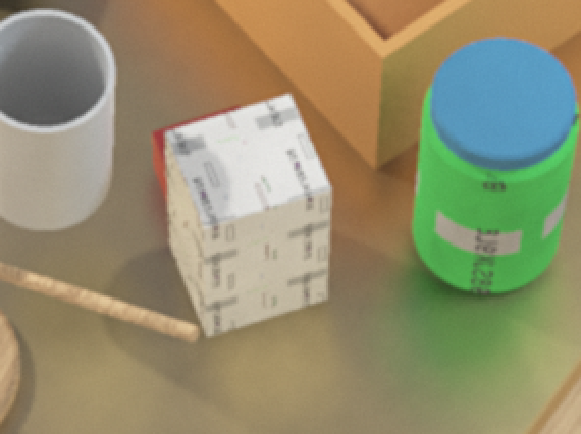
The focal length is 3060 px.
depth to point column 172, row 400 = 1.74 metres
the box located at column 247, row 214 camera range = 1.66 metres
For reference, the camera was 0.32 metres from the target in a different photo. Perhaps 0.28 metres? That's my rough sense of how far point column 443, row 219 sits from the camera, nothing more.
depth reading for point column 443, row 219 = 1.72 metres
